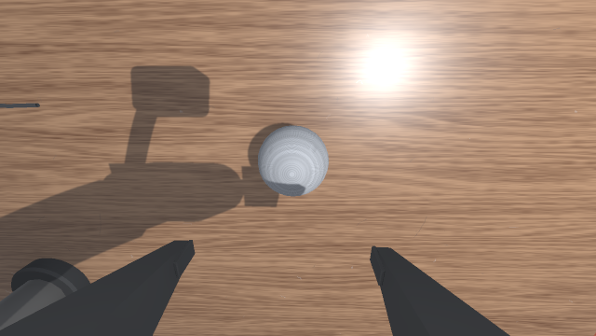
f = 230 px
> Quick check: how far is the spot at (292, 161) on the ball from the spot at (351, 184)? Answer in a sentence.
The Euclidean distance from the spot at (292, 161) on the ball to the spot at (351, 184) measures 0.104 meters.
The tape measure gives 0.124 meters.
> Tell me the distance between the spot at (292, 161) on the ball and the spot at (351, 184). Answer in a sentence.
The Euclidean distance from the spot at (292, 161) on the ball to the spot at (351, 184) measures 0.124 meters.
